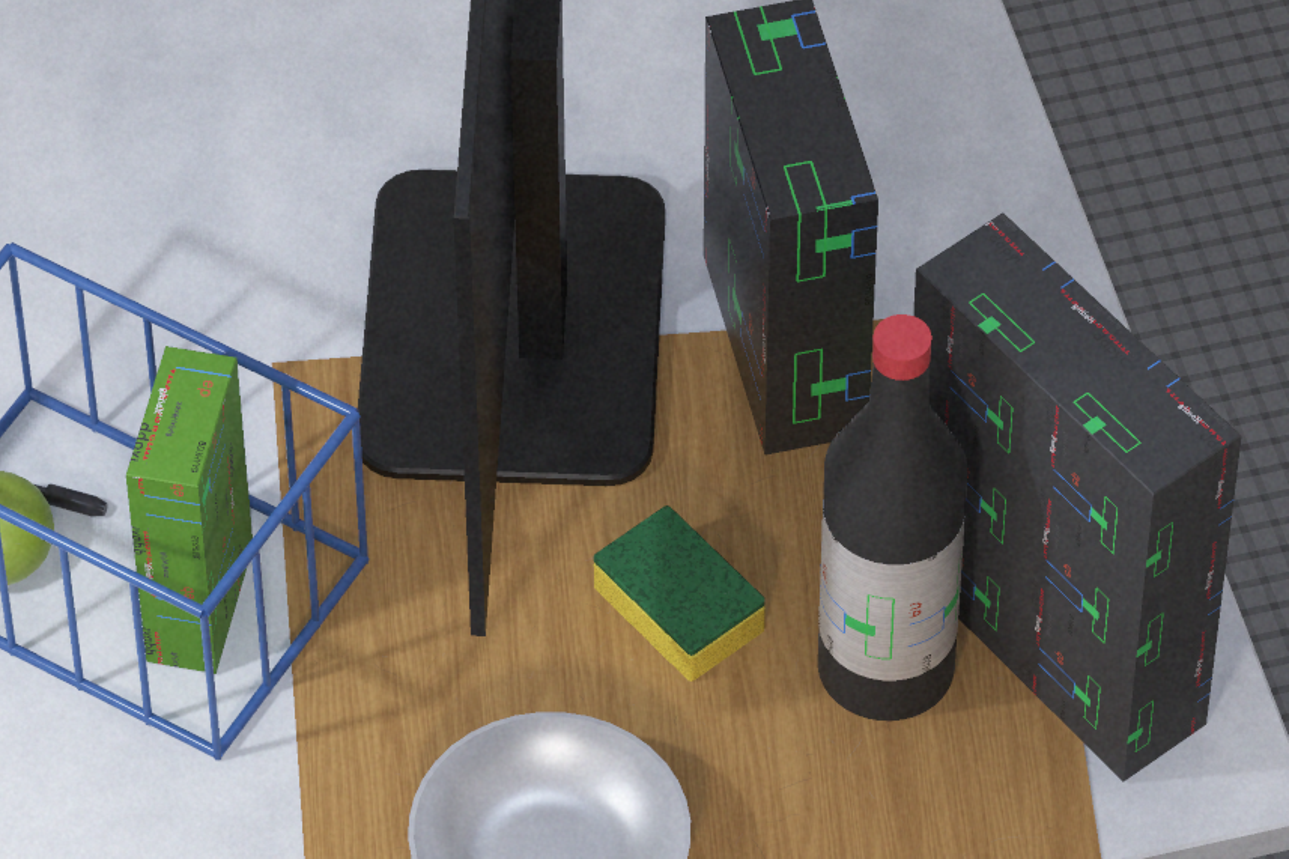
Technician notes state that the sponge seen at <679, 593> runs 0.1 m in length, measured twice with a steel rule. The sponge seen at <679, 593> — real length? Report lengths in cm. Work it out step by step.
True size = 10.0 cm (your figure)
Answer: 10.0 cm
